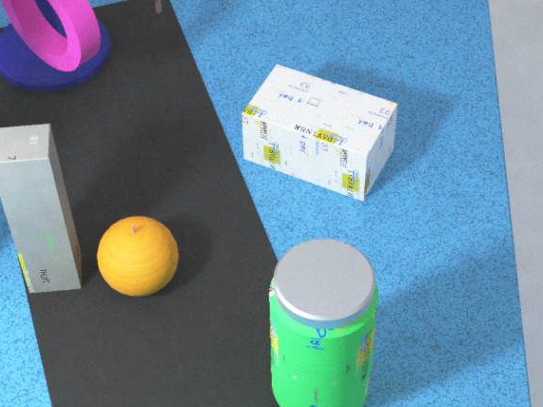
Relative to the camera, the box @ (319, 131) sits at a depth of 40.9 in.
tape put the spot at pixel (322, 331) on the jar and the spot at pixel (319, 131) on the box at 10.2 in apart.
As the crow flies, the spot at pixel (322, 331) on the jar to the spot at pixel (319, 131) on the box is 10.2 in.
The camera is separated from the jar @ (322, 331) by 29.4 in.
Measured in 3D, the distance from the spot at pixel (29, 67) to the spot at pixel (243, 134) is 9.4 in.
